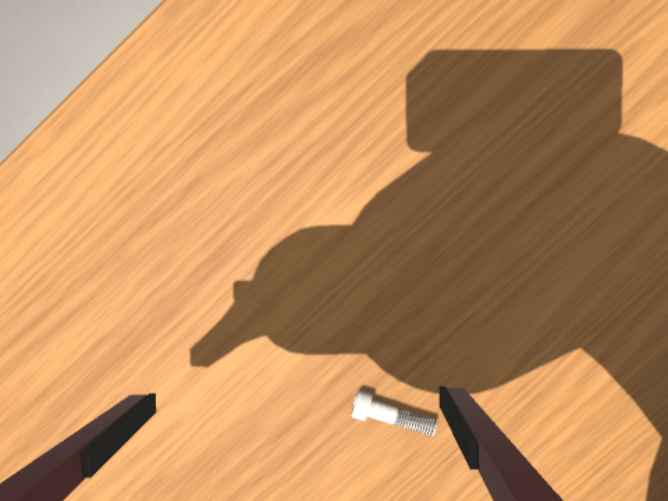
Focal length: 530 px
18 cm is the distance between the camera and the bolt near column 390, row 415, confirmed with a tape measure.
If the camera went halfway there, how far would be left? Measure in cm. 9 cm.
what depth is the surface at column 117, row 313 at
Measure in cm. 19.1 cm.
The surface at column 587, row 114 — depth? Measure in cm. 17.7 cm.
